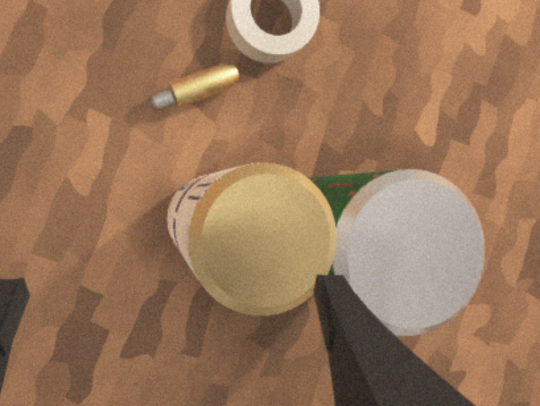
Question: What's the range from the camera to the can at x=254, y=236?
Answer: Around 15.7 cm.

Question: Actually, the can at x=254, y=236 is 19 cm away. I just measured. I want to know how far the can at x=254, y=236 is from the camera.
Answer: 19 cm.

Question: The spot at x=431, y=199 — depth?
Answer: Around 22.8 cm.

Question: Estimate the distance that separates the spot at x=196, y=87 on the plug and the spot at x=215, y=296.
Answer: Around 18.2 cm.

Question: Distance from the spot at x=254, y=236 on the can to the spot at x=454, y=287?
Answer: Around 10.6 cm.

